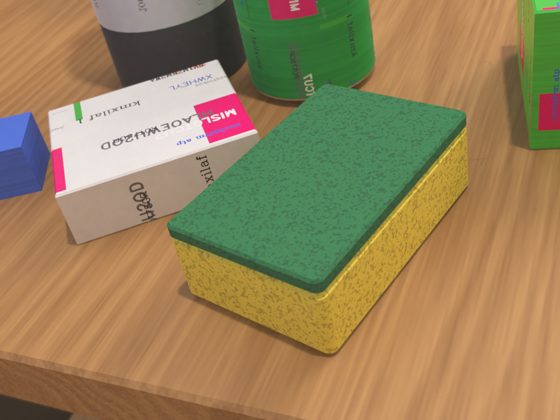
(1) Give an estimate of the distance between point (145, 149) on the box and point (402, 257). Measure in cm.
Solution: 12 centimeters
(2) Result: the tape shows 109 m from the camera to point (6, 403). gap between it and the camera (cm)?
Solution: Roughly 109 centimeters. The 109 m figure must have the wrong number or unit.
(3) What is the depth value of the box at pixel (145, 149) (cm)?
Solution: 31 centimeters
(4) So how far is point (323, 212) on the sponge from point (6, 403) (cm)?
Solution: 99 centimeters
